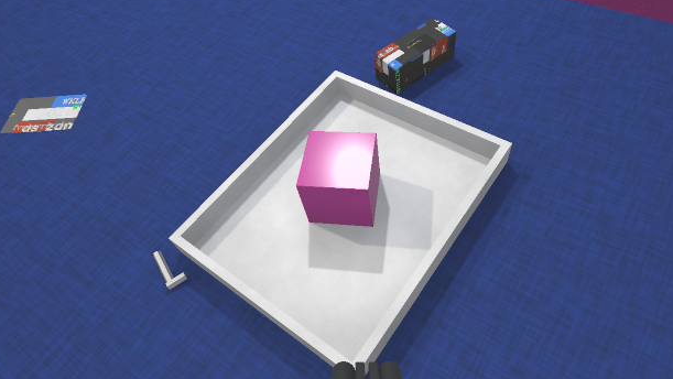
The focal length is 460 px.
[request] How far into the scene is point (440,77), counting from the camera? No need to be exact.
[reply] 19 inches
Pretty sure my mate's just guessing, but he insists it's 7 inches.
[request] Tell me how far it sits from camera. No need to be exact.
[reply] 19 inches
